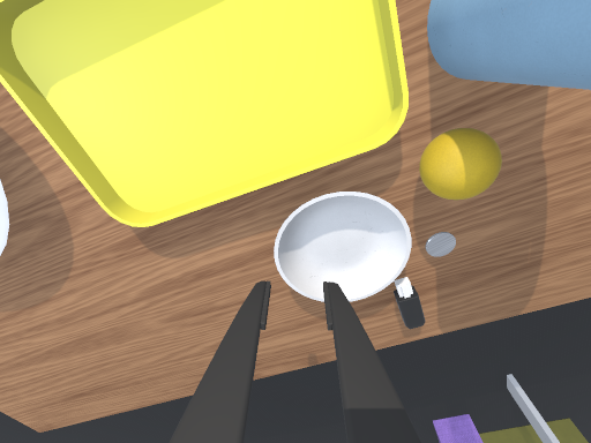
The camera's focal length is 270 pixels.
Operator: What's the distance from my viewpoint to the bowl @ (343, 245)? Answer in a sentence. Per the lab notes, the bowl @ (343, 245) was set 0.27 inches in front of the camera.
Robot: I think there's been a mix-up: it looks like 9 inches, not 0.27 inches.
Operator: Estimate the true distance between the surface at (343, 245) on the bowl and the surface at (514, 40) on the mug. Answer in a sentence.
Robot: That's roughly 6 inches.
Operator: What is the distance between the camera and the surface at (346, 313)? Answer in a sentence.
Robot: It's roughly 5 inches from the lens.
